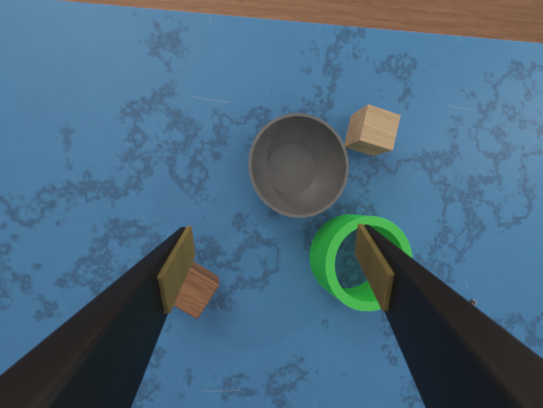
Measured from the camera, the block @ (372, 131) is 30.4 centimeters away.
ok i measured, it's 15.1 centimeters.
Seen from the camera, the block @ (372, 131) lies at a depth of 15.1 centimeters.
